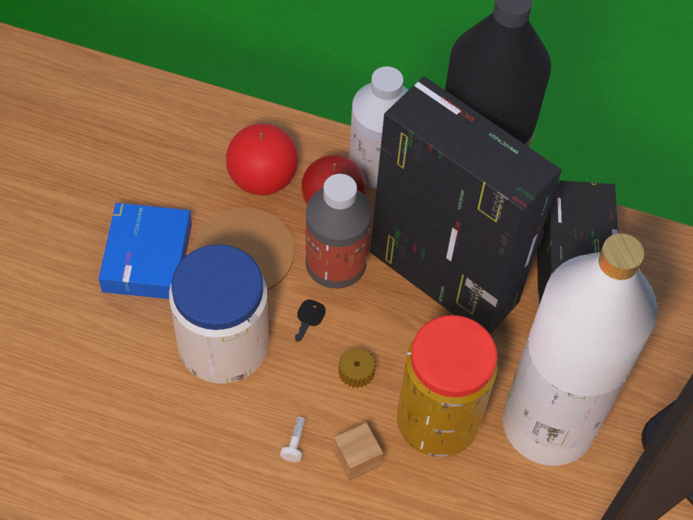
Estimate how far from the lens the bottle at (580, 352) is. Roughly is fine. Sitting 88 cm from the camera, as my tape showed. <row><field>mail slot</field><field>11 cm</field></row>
88 cm

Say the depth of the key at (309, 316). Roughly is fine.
roughly 111 cm

